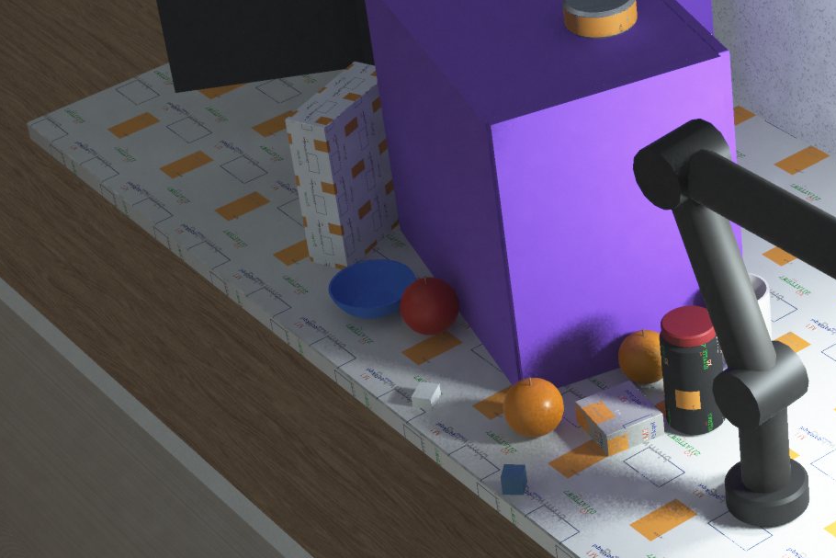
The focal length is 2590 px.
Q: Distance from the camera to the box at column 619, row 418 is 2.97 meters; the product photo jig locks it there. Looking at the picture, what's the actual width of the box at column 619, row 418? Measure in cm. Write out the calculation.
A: Distance from the camera ≈ 297.0 cm (as stated)
Edge pixels: (586, 431), (652, 404)
Size in the image = sqrt((652 - 586)^2 + (431 - 404)^2) = 71 px
Physical size = distance from the camera * size in the image / focal length = 297.0 * 71 / 2590 = 8.1 cm
